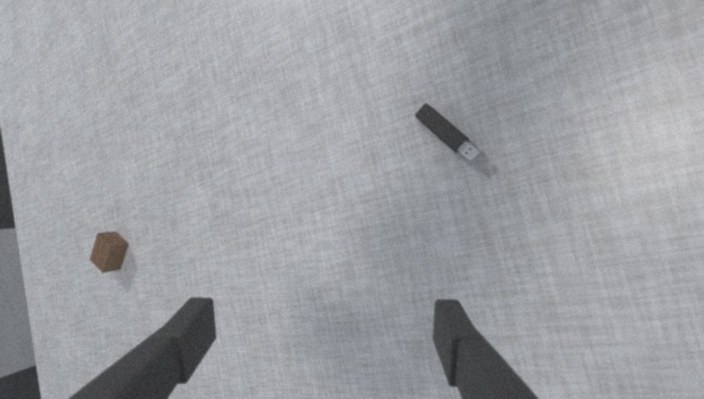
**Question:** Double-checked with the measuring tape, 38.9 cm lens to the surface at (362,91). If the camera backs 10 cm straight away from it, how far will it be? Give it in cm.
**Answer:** 48.9 cm

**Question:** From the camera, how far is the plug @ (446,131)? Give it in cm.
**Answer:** approx. 33.3 cm

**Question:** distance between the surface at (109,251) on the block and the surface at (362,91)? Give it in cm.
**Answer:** approx. 47.5 cm

